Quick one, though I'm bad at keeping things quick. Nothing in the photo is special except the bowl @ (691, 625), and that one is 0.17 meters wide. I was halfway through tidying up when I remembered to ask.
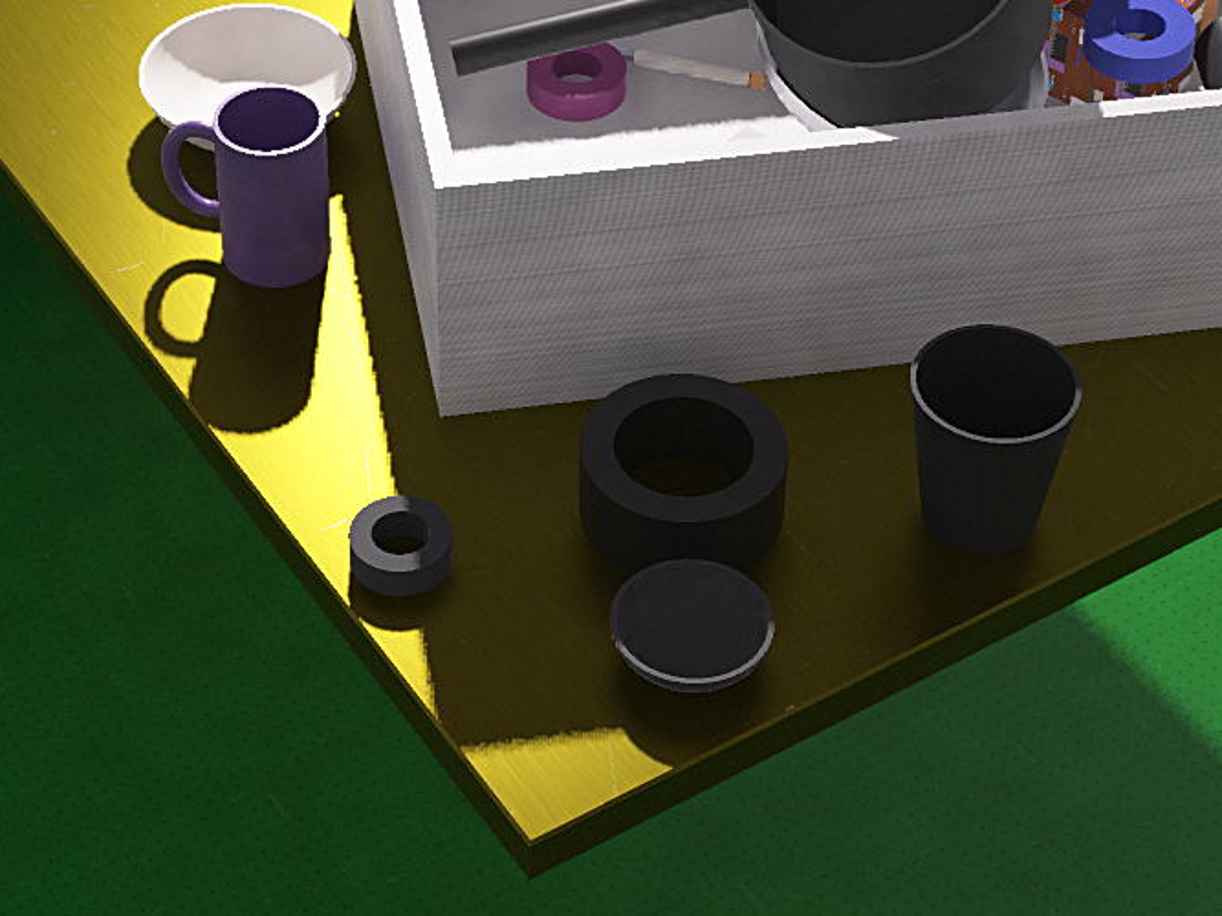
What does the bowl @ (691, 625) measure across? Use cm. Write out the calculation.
True size ≈ 17.0 cm (given)
Answer: 17.0 cm
